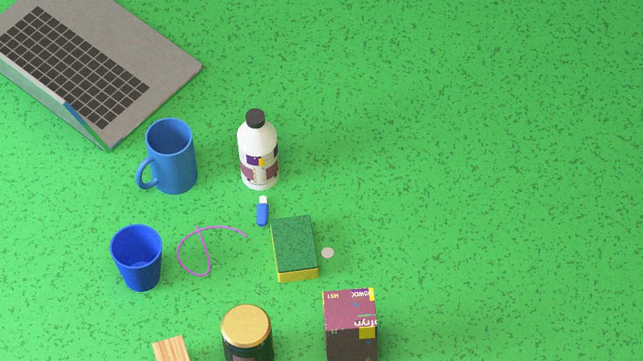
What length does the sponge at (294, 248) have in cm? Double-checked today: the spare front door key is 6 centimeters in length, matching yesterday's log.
10 centimeters.
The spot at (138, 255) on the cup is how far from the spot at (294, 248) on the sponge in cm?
24 centimeters.
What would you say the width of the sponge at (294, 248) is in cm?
6 centimeters.
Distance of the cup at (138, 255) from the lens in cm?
286 centimeters.
